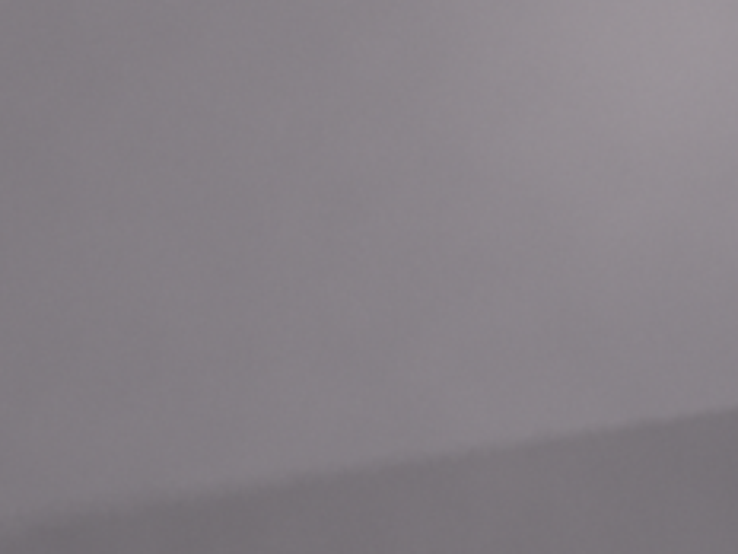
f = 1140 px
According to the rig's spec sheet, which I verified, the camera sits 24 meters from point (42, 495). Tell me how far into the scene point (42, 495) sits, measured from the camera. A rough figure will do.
Roughly 0.28 meters. The 24 meters figure must have the wrong number or unit.
